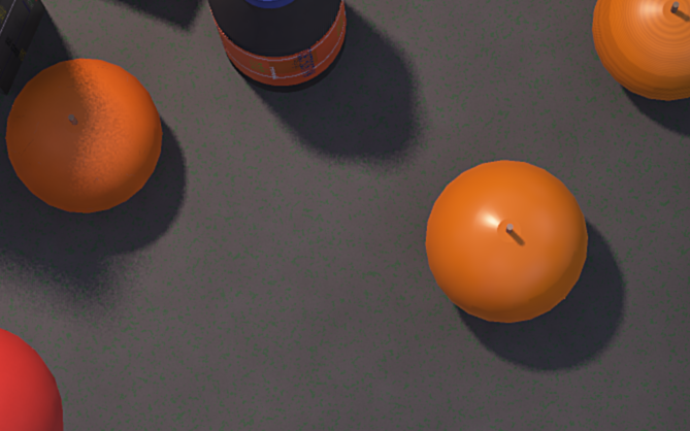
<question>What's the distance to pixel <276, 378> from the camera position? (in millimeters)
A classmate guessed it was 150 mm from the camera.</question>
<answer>About 1044 mm from the camera.</answer>
